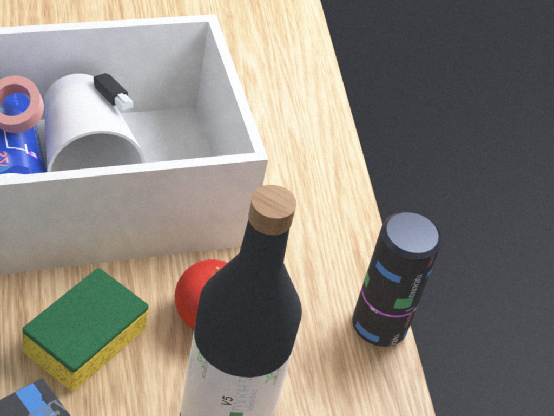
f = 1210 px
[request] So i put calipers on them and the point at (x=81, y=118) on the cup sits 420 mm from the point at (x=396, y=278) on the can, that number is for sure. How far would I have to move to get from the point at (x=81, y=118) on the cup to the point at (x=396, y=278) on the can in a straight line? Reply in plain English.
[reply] The direct distance between the point at (x=81, y=118) on the cup and the point at (x=396, y=278) on the can works out to 420 mm.
